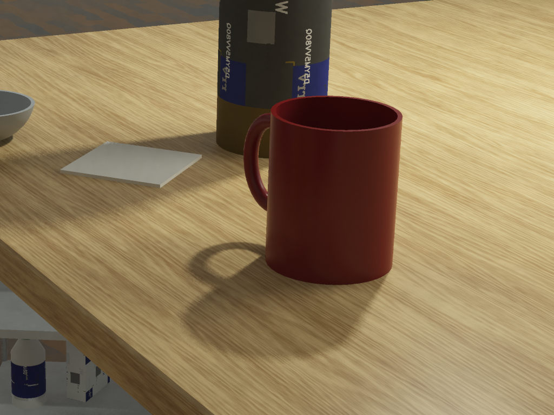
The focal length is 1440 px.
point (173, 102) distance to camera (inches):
50
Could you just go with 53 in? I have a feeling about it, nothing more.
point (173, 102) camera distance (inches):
50
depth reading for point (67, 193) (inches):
40
